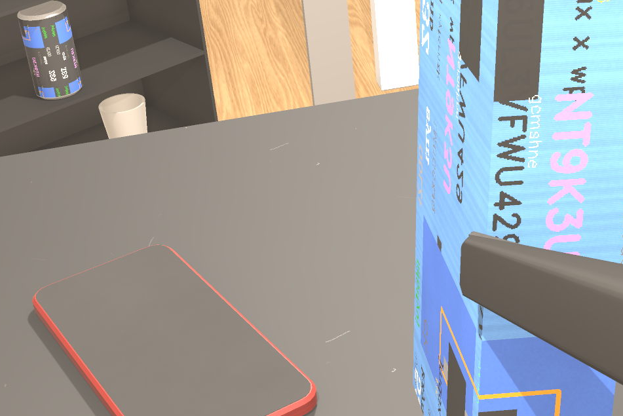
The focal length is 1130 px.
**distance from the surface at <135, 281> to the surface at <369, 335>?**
~4.8 in.

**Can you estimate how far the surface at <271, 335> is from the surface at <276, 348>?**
~0.9 in.

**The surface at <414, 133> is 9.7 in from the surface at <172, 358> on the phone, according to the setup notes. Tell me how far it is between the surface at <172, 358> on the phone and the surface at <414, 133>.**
9.7 in.

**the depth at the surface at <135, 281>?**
~21.6 in.

